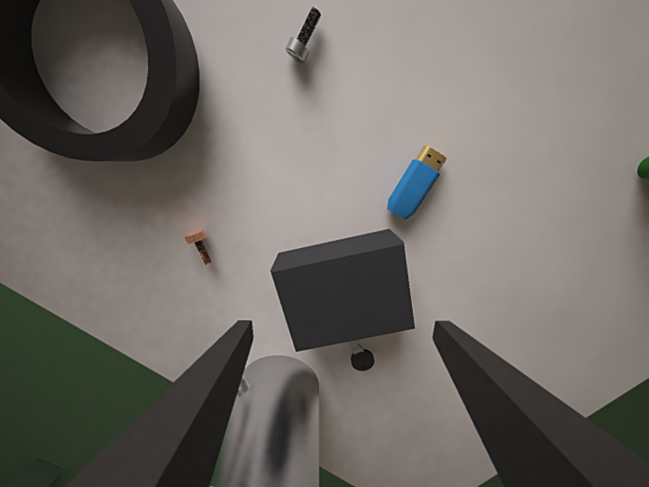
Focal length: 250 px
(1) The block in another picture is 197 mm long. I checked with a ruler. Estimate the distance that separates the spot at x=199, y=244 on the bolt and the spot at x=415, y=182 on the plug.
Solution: Roughly 143 mm
